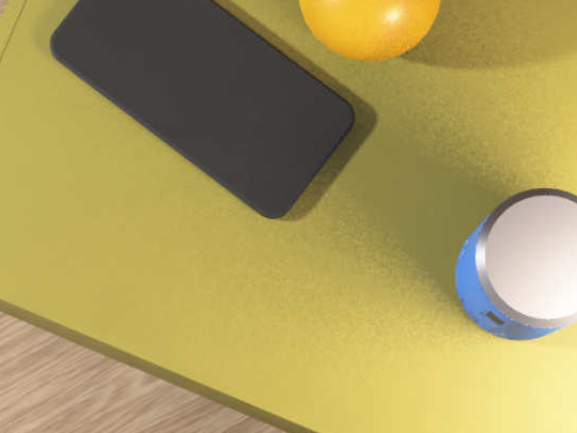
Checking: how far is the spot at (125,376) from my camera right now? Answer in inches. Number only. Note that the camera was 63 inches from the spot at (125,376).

63

